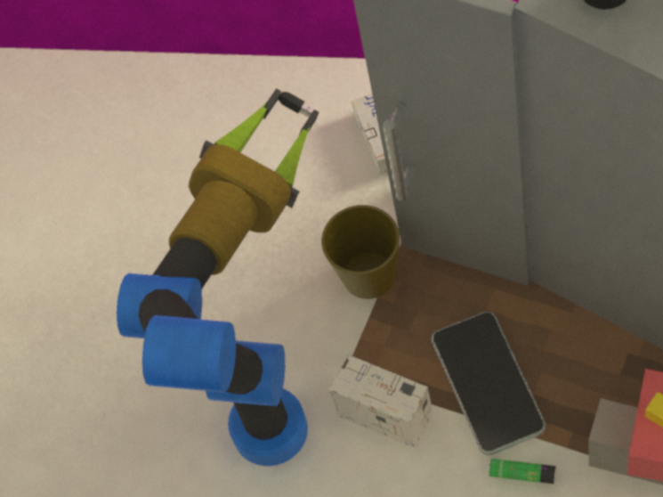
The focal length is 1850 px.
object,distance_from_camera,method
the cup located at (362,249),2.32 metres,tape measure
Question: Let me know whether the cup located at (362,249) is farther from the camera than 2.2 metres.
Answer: Yes

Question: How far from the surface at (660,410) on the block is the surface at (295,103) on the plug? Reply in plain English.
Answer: 0.58 metres

